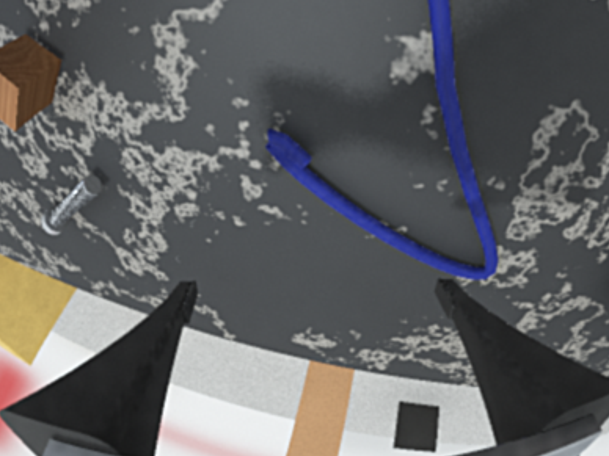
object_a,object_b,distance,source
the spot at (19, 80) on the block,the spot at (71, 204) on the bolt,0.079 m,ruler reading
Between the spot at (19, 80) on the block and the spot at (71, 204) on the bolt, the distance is 0.079 m.
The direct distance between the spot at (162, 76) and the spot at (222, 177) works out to 0.049 m.
